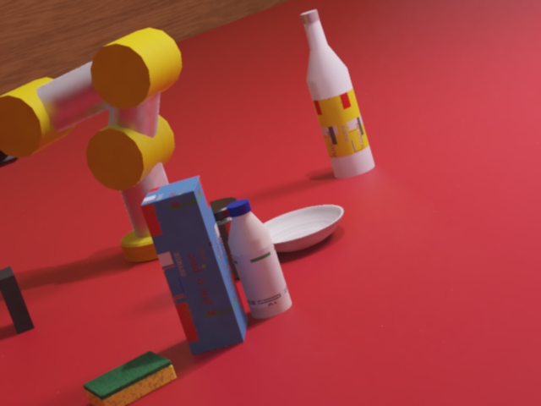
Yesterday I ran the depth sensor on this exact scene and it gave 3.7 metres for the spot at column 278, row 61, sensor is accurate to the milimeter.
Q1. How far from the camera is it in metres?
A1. The stated value is 3.7 metres.

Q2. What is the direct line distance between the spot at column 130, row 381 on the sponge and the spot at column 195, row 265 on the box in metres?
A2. I get 0.16 metres.

